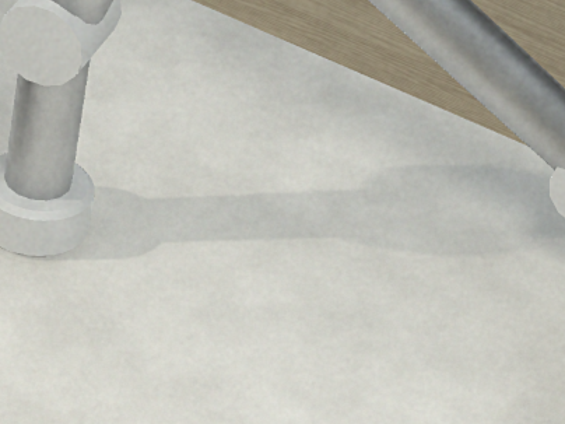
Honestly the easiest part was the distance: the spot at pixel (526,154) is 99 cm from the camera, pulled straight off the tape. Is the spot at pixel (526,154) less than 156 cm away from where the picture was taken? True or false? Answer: true
